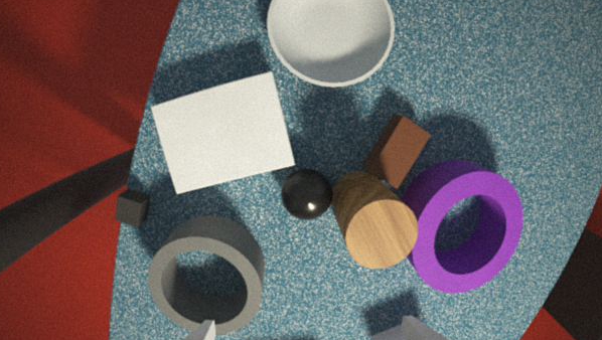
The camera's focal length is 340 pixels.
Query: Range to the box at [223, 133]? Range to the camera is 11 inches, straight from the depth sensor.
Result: 11 inches
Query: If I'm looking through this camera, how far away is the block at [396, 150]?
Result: 12 inches
